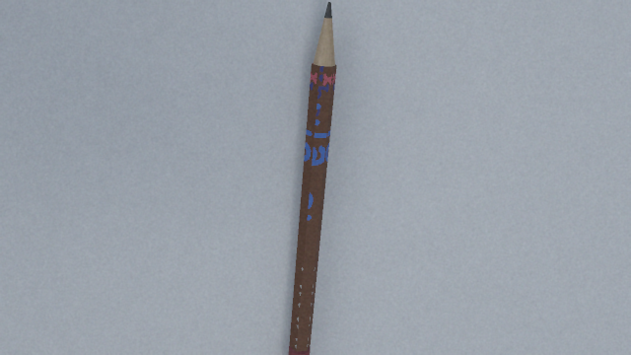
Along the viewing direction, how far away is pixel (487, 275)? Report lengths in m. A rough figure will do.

0.22 meters.

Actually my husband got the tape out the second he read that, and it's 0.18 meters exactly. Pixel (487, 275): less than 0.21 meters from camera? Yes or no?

Yes.

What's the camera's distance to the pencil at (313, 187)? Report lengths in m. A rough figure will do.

0.15 meters.

